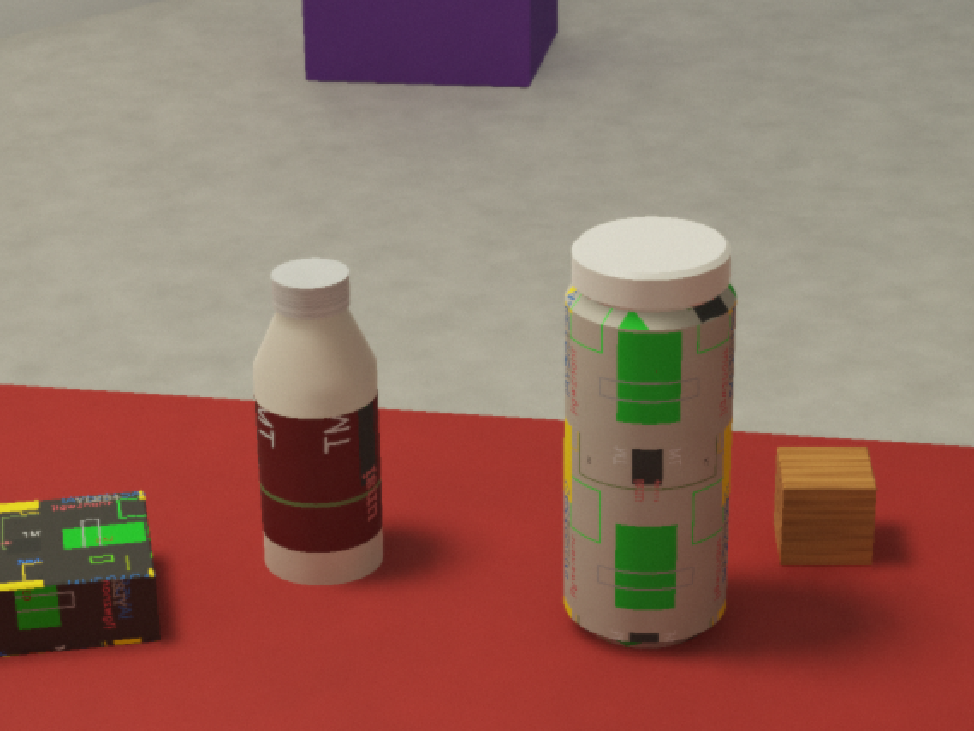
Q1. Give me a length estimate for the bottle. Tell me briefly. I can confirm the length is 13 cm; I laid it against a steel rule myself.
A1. Based on your figure, 13 cm.

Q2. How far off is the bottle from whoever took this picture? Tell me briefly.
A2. Depth: 98.4 cm.

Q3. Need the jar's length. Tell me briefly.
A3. 15.9 cm.

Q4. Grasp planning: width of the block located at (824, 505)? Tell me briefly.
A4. 3.9 cm

